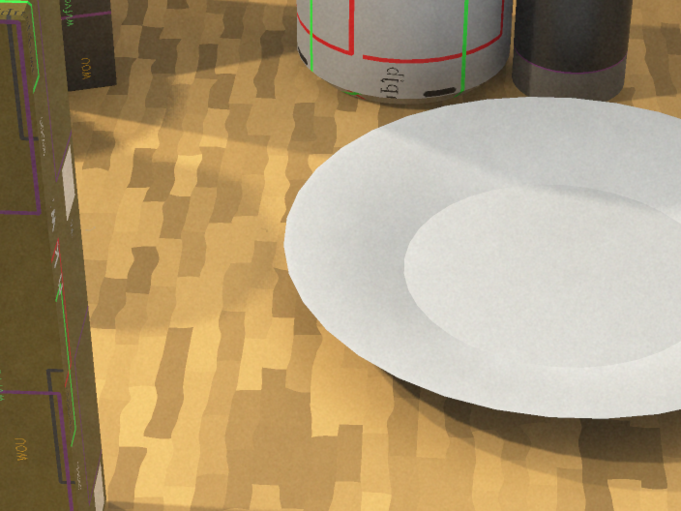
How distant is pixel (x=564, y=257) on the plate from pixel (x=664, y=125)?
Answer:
8.2cm
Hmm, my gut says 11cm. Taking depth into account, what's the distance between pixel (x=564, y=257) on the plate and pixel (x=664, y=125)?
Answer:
8.2cm
